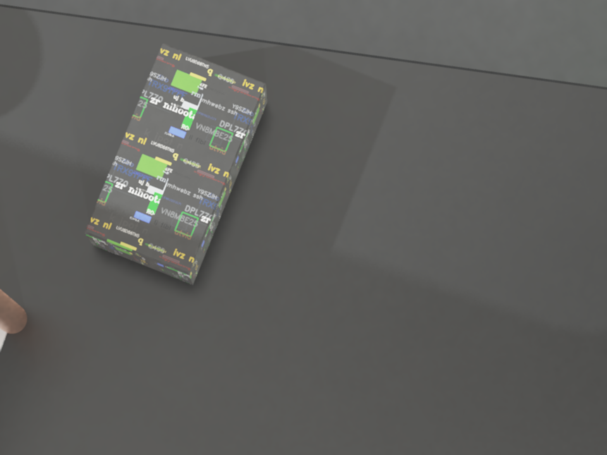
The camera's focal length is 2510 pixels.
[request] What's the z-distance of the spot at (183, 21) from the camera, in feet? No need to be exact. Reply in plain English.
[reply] Seen from the camera, the spot at (183, 21) lies at a depth of 7 feet.
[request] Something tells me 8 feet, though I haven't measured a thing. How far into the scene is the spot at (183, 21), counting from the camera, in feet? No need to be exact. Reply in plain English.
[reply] The distance between the lens and the spot at (183, 21) is 7 feet.
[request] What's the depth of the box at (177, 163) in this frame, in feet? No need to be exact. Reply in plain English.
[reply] In camera coordinates, the box at (177, 163) has a depth of 5 feet.
